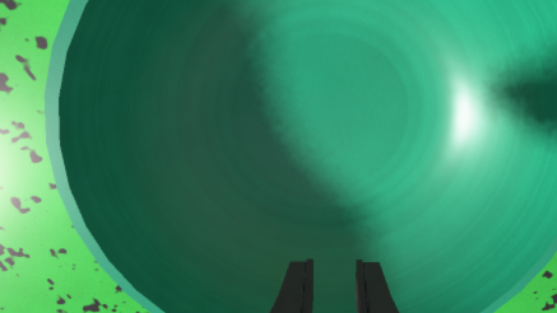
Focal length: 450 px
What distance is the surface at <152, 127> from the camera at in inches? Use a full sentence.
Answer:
The range from the camera to the surface at <152, 127> is 5.4 inches.
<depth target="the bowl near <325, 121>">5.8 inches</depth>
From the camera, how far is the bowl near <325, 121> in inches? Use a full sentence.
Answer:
Seen from the camera, the bowl near <325, 121> lies at a depth of 5.8 inches.
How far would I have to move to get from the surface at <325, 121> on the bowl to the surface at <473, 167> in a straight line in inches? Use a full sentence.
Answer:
The straight-line distance between the surface at <325, 121> on the bowl and the surface at <473, 167> is 2 inches.
